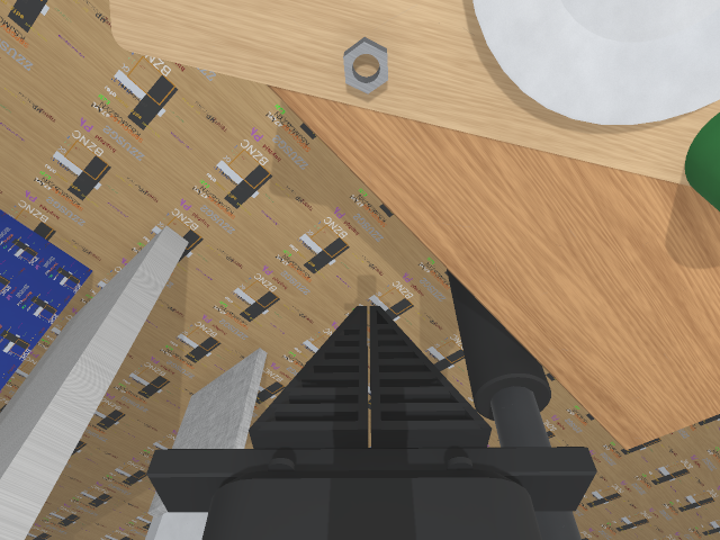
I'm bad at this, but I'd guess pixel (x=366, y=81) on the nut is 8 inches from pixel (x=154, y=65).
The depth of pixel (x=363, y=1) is 14 inches.
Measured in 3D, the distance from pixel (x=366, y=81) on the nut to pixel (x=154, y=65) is 38 inches.
